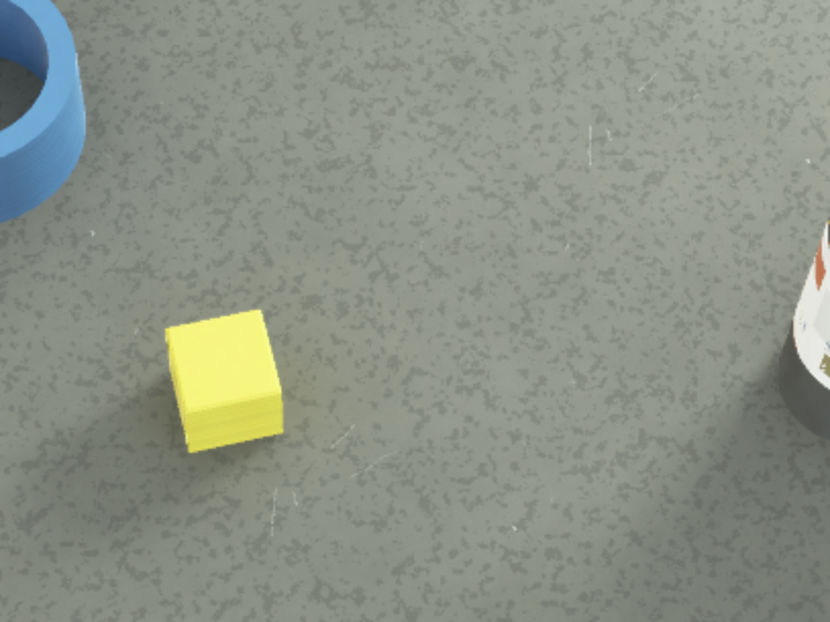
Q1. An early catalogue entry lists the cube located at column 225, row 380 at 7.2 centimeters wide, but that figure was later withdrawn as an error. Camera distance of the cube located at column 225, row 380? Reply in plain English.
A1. Around 93.7 centimeters.

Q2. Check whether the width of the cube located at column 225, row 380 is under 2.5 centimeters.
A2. no

